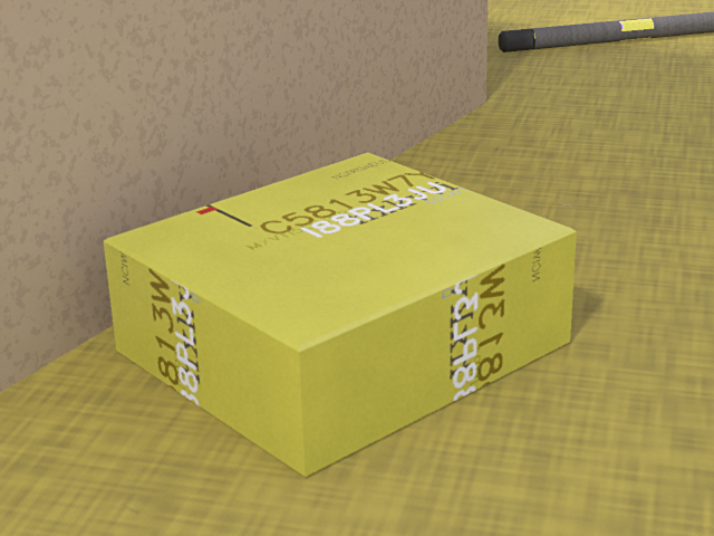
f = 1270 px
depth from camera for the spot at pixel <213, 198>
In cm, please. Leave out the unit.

34.2

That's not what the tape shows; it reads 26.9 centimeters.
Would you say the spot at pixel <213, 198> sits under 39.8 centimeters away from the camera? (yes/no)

Yes

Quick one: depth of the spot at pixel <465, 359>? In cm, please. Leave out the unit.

21.9

